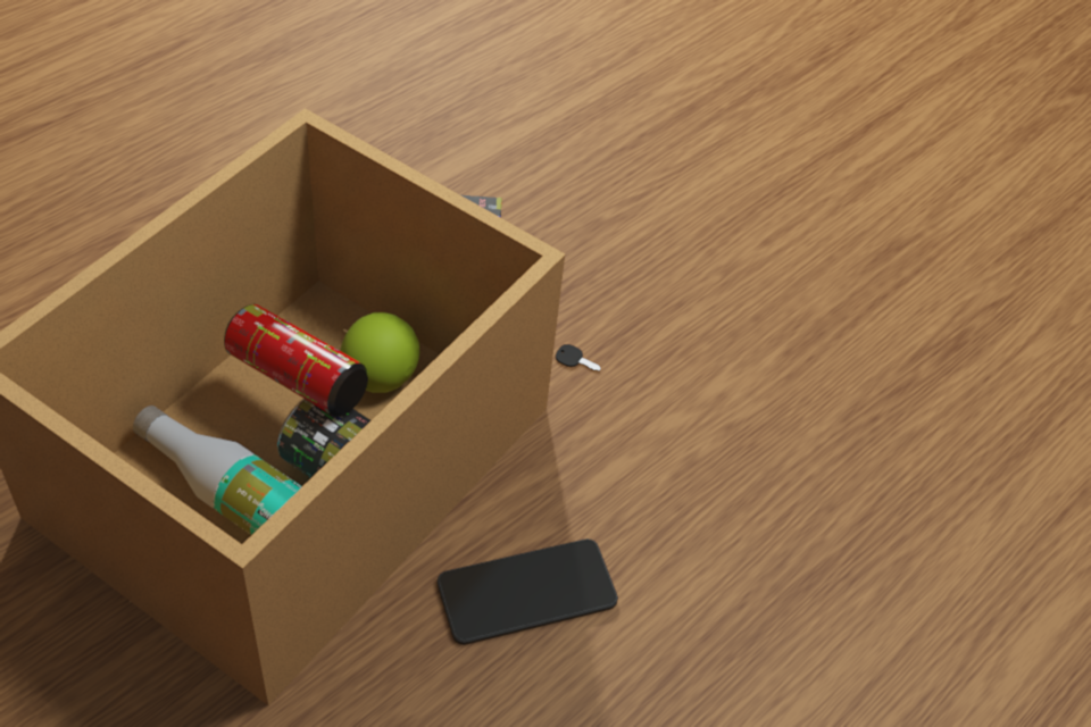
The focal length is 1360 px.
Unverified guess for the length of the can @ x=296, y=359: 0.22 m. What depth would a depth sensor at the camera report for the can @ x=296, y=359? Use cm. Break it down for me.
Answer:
Real size ≈ 14.1 cm
Endpoints: (229, 321), (361, 397)
Size in pixels = √((361 − 229)² + (397 − 321)²) = 152 px
Depth = focal length × real size / size in pixels = 1360 × 14.1 / 152 = 126.2 cm
